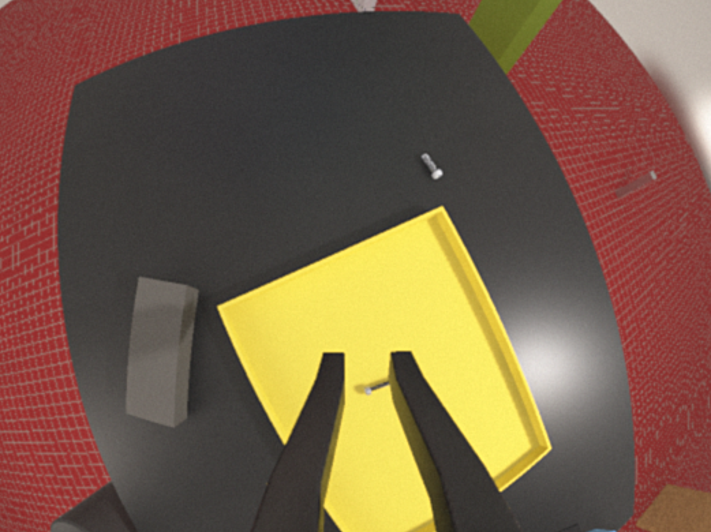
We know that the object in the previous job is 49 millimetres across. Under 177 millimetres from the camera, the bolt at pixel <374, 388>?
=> no
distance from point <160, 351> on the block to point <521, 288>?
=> 300 millimetres
